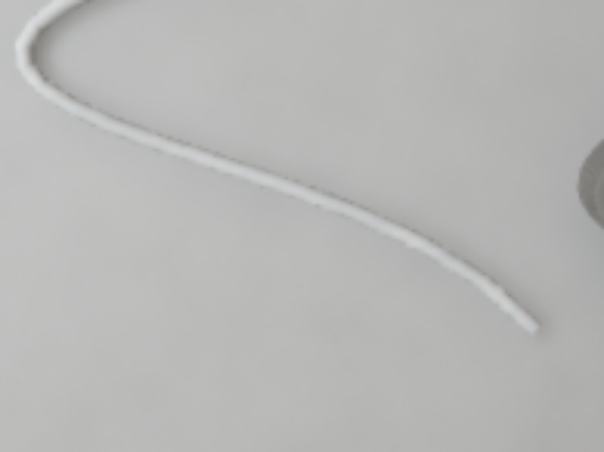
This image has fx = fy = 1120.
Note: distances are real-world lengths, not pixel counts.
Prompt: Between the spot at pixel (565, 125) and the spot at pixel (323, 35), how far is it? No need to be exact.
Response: 9 centimeters

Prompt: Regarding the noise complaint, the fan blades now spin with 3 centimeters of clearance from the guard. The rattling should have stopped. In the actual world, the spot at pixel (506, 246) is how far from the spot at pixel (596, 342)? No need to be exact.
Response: 5 centimeters

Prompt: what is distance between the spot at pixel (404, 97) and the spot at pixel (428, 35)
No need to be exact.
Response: 2 centimeters

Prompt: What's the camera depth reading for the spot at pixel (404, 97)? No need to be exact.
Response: 40 centimeters

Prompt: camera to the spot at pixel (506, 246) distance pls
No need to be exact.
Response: 41 centimeters

